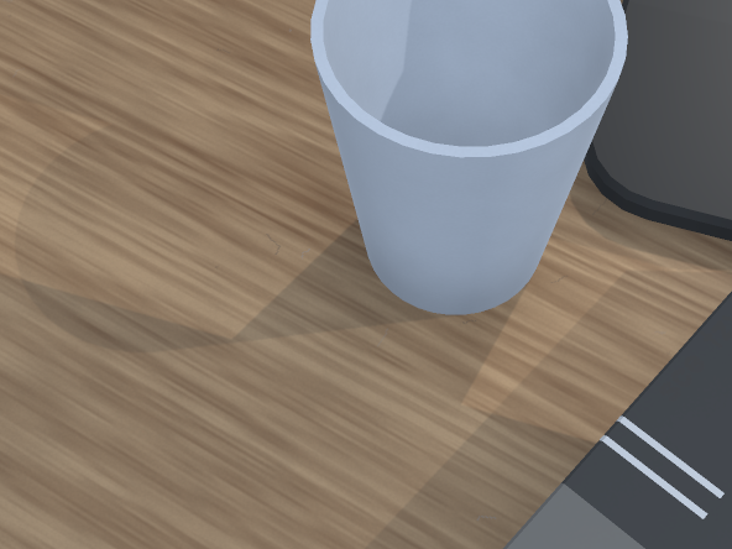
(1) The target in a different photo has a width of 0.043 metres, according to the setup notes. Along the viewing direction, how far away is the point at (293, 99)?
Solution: approximately 0.434 metres
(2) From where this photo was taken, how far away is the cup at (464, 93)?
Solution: approximately 0.39 metres
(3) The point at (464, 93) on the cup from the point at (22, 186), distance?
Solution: approximately 0.141 metres
